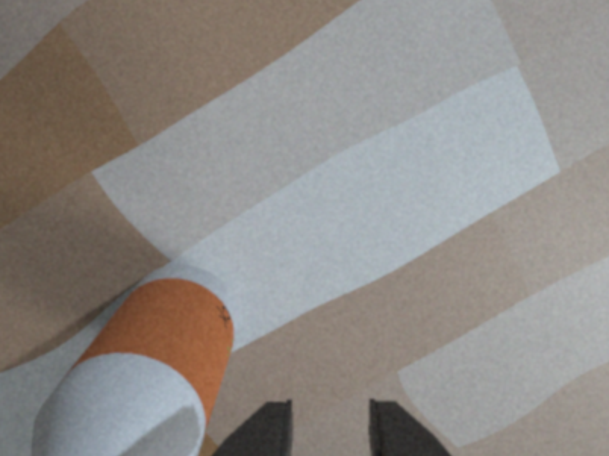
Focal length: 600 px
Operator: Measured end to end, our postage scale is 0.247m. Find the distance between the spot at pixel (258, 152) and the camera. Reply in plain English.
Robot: About 0.233m.
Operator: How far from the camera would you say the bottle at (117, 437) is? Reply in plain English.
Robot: Roughly 0.151m from the viewpoint.
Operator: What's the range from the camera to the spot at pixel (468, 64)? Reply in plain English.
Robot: The spot at pixel (468, 64) sits about 0.221m away.
